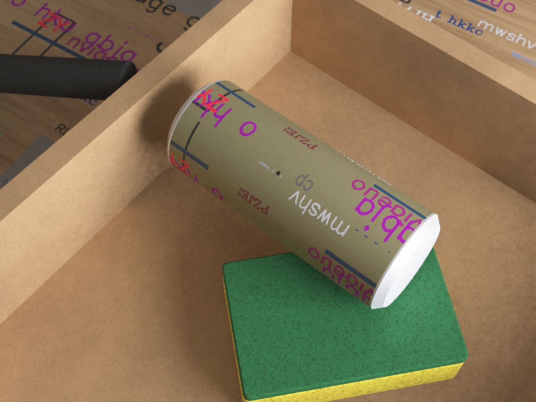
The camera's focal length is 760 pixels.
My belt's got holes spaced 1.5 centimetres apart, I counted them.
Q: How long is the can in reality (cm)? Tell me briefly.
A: The span of the can along its longest direction is 13.8 centimetres.
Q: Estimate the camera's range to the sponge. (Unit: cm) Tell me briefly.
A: The camera is separated from the sponge by 36.3 centimetres.
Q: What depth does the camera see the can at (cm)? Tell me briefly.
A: The can sits 34.5 centimetres from the camera.
